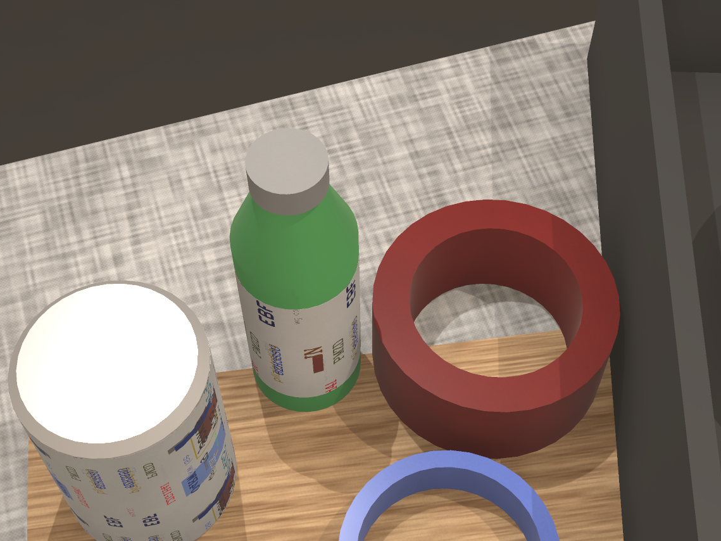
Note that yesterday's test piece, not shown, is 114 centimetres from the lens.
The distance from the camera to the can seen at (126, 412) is 43 centimetres.
